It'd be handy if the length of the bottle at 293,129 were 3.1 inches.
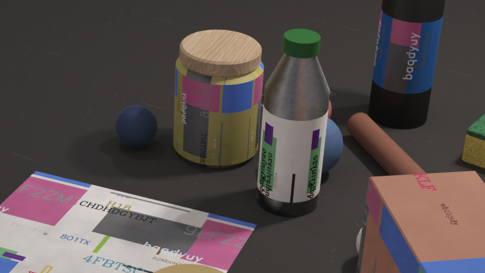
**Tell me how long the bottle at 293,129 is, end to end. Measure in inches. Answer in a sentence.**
The span of the bottle at 293,129 along its longest direction is 6.4 inches.

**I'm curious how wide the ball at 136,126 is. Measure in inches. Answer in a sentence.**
Measured across, the ball at 136,126 comes to 1.5 inches.

